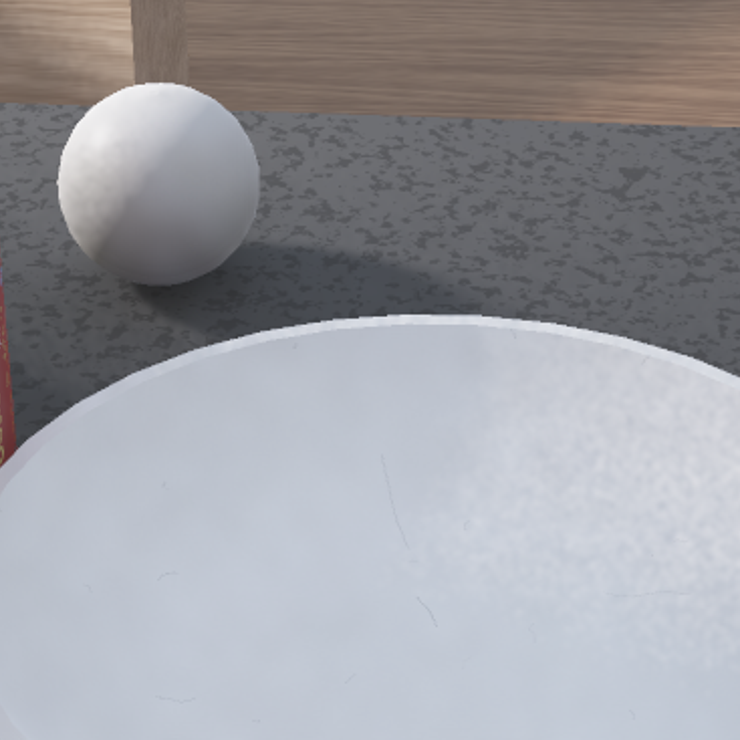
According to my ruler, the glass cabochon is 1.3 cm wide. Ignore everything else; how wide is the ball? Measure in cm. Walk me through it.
Depth ≈ 46.6 cm
Opposite edges: (88, 113), (229, 254)
Apparent size = √((229 − 88)² + (254 − 113)²) = 199 px
Focal length ≈ 2540 px
True size = depth × apparent size ÷ focal length = 46.6 × 199 ÷ 2540 = 3.7 cm
